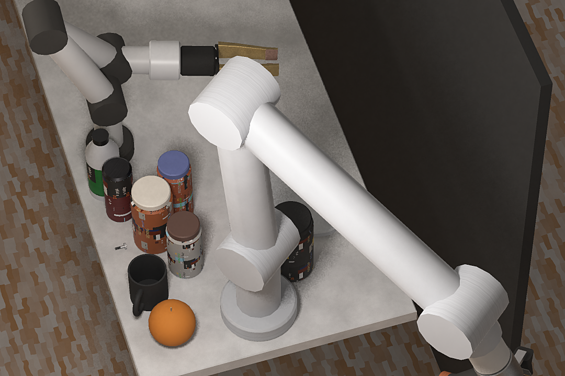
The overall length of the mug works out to 0.1 metres.
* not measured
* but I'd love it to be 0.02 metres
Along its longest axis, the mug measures 0.1 metres.
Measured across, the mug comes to 0.07 metres.
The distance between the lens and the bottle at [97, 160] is 4.72 metres.
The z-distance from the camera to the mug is 4.7 metres.
